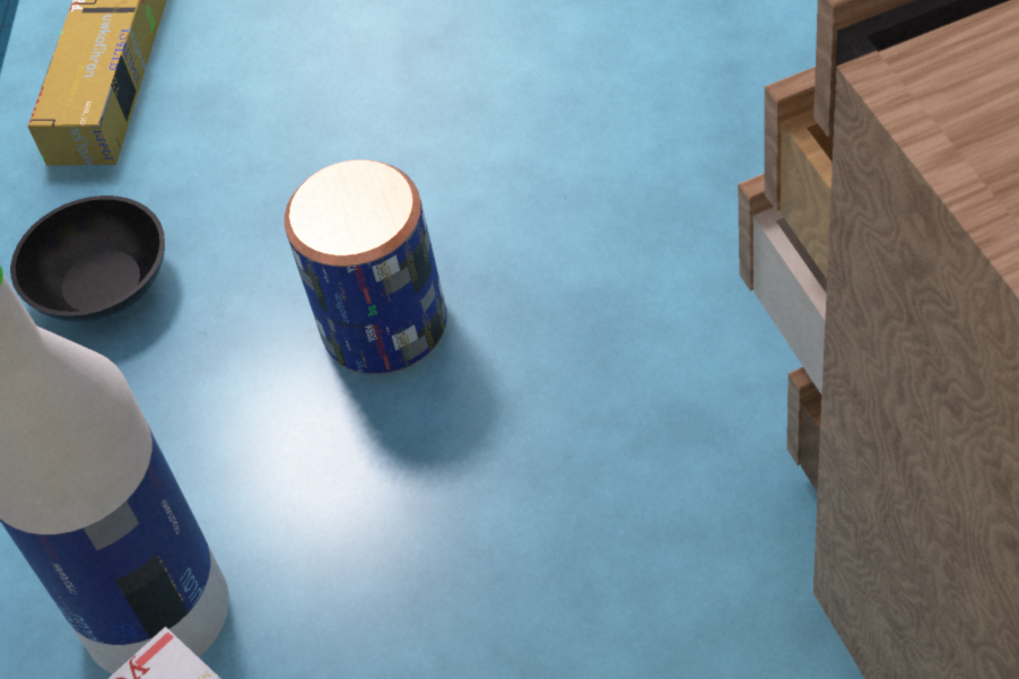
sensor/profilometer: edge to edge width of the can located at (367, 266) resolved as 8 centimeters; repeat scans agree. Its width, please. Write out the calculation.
Real size = 8.0 cm (from the question)
No estimate is needed, so the answer is 8.0 cm.
